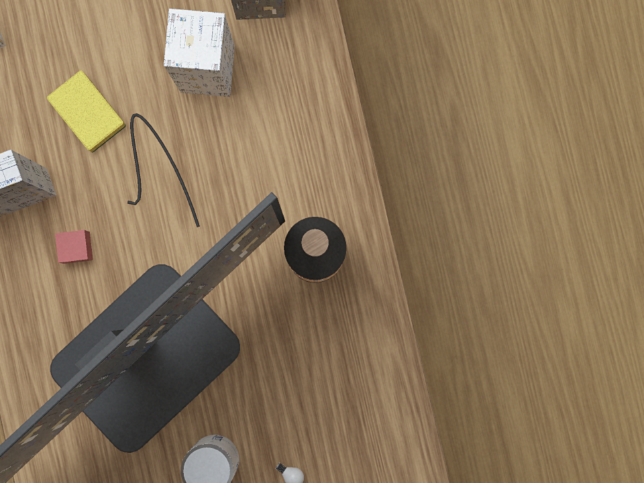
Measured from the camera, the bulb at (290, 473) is 5.3 feet away.
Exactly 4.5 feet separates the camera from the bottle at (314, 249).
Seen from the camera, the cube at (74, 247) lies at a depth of 5.4 feet.
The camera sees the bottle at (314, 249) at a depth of 4.5 feet.
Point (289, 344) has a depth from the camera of 5.5 feet.
